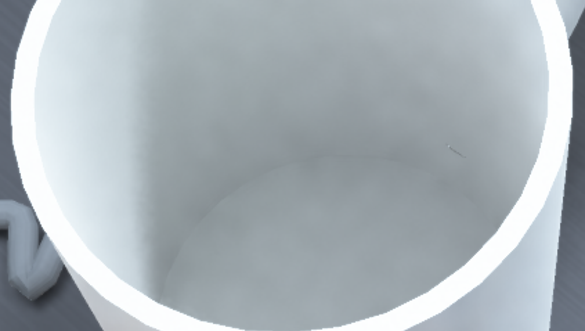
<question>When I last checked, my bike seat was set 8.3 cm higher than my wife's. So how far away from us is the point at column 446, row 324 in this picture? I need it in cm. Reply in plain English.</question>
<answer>The camera depth at the point at column 446, row 324 is 24.8 cm.</answer>
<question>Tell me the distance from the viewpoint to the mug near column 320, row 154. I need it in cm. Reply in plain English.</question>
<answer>The z-distance from the camera to the mug near column 320, row 154 is 36.3 cm.</answer>
